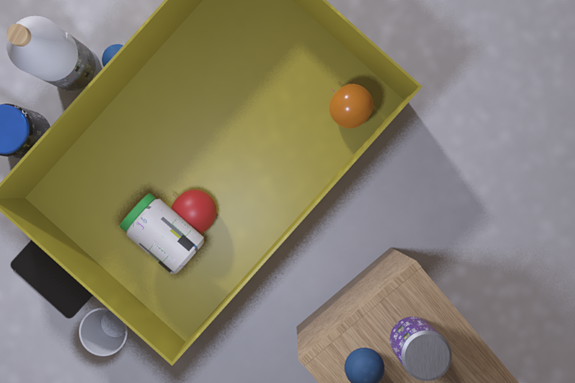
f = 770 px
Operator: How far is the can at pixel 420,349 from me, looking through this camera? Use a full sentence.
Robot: The camera sees the can at pixel 420,349 at a depth of 999 millimetres.
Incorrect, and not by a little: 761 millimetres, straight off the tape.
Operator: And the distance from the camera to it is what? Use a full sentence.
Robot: The camera is separated from the can at pixel 420,349 by 761 millimetres.
